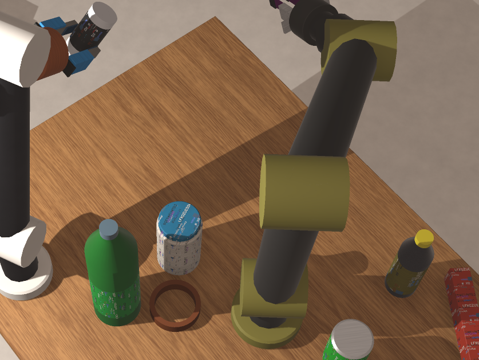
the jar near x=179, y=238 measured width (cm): 8
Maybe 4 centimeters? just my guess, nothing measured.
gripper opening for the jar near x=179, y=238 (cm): 8
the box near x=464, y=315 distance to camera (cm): 172
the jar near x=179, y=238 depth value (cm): 166
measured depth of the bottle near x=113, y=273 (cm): 154
